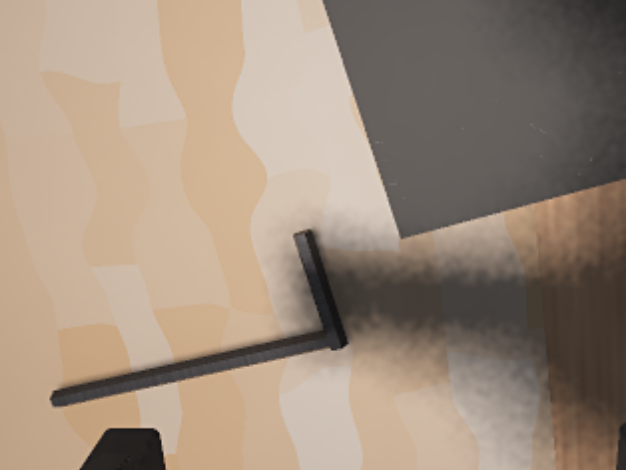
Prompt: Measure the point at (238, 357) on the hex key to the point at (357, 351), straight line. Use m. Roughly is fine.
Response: 0.03 m

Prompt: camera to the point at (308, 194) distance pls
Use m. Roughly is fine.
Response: 0.19 m

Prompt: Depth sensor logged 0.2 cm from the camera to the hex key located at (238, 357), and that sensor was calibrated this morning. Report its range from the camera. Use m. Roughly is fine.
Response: I think there's been a mix-up: it looks like 0.2 m, not 0.2 cm.

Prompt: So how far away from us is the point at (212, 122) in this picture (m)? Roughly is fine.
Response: 0.19 m

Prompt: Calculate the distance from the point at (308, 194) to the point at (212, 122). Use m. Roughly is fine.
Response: 0.03 m

